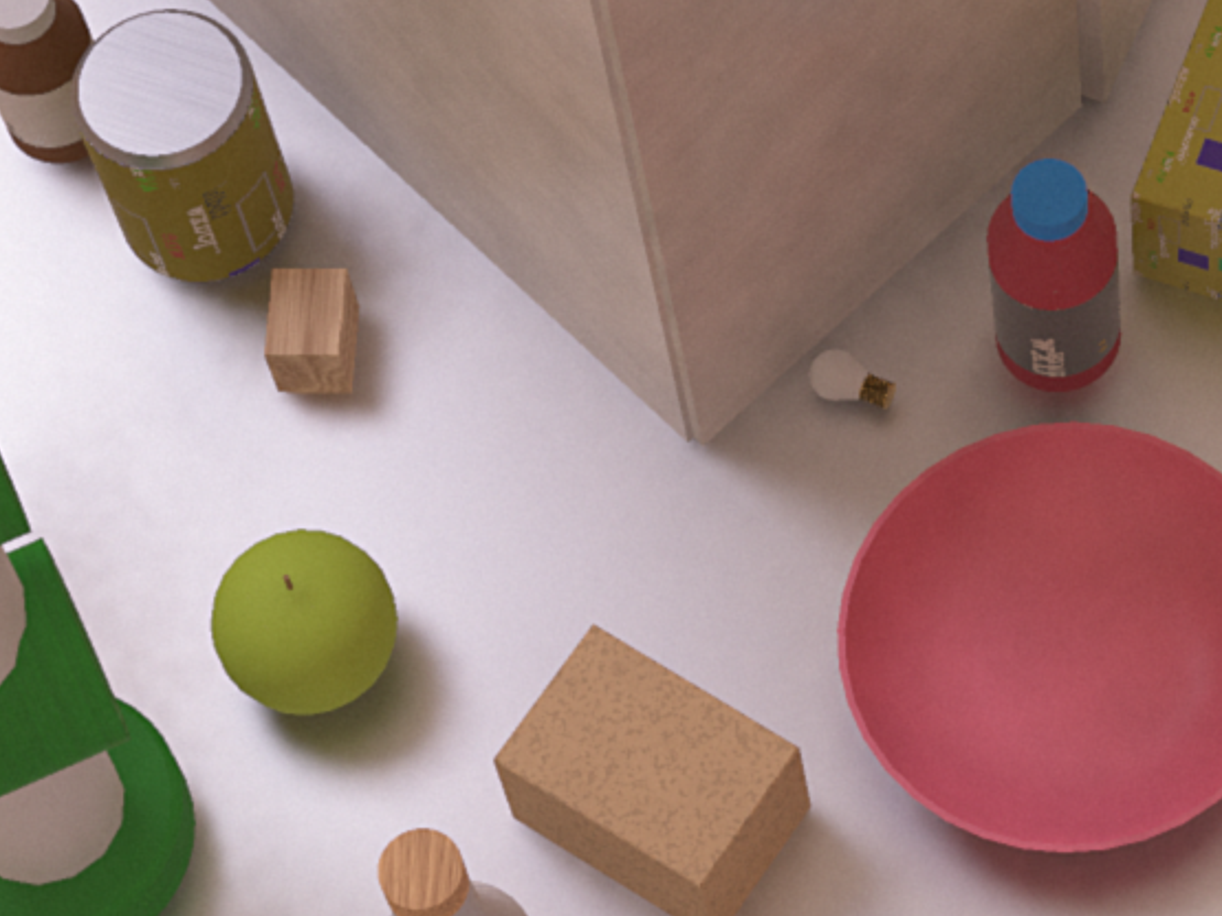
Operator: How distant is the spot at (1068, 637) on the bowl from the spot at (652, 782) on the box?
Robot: Close to 19 centimeters.
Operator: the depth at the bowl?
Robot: Estimated at 204 centimeters.
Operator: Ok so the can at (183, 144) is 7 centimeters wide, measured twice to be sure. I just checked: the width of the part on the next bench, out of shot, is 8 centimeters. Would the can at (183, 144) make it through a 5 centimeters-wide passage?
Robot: no
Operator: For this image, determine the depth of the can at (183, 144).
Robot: The depth is 199 centimeters.
